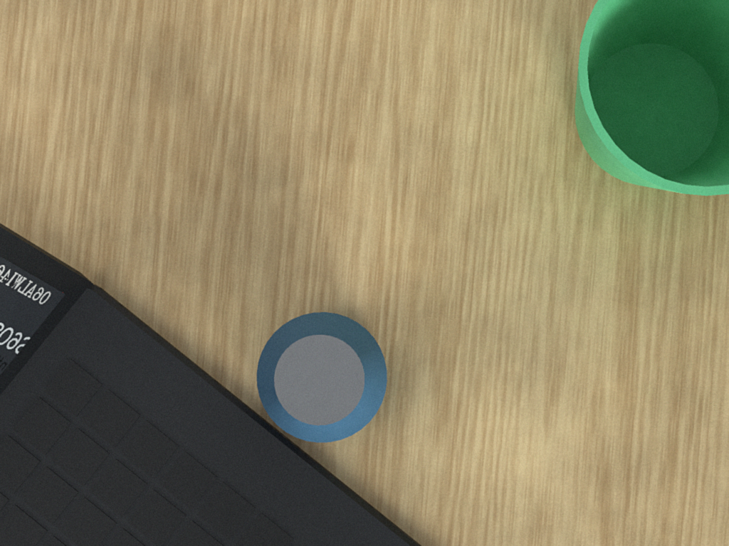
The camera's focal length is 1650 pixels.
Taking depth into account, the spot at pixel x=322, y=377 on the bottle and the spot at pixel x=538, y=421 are 135 mm apart.
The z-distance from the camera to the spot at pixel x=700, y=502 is 649 mm.
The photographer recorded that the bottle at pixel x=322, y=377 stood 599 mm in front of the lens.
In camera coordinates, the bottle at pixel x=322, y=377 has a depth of 599 mm.
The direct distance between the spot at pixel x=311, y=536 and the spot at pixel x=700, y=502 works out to 168 mm.
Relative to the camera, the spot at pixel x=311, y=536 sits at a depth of 698 mm.
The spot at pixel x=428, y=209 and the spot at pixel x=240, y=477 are 141 mm apart.
